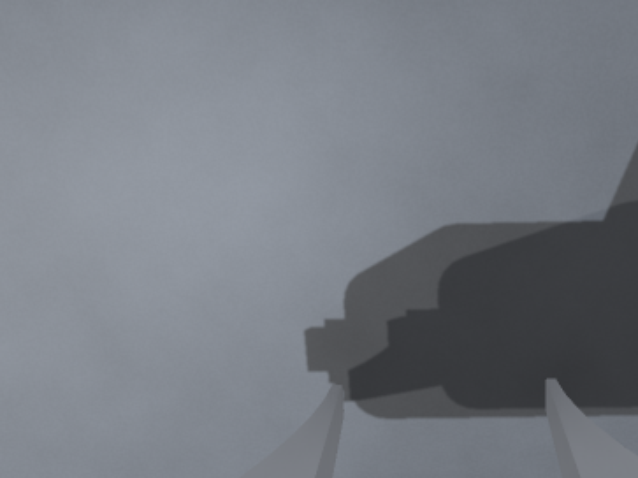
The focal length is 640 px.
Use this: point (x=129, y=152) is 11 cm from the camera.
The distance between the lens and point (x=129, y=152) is 11 cm.
